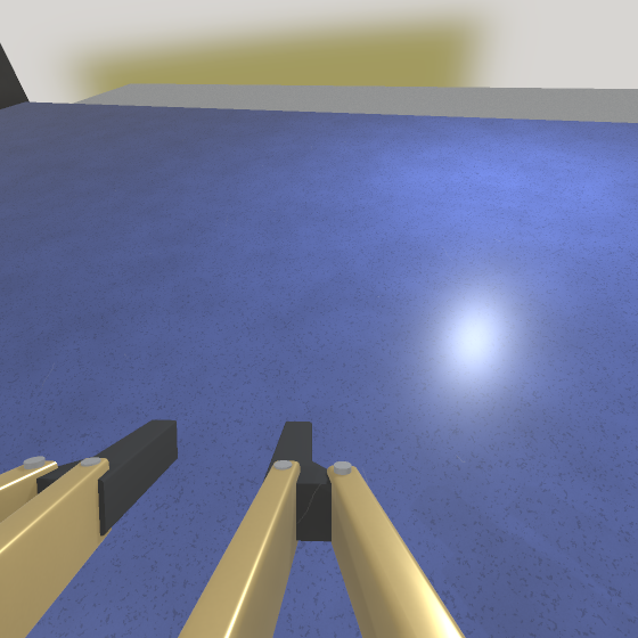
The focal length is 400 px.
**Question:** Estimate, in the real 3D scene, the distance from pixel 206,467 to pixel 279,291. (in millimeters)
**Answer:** 186 mm

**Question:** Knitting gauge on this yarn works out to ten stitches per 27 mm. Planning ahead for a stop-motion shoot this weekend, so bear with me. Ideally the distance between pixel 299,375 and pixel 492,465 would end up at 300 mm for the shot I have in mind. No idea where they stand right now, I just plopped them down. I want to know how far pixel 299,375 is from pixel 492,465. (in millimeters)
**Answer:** 145 mm

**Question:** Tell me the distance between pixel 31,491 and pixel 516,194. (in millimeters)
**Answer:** 559 mm

